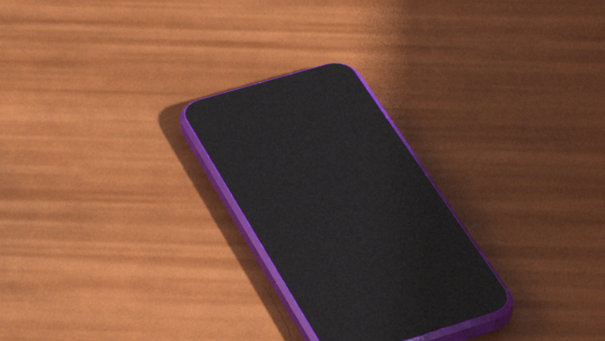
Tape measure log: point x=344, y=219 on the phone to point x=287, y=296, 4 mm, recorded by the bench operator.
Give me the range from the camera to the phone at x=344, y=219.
86.3 centimetres
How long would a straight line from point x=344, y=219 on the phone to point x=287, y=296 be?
4 mm can't be right. It looks like about 4 centimetres.
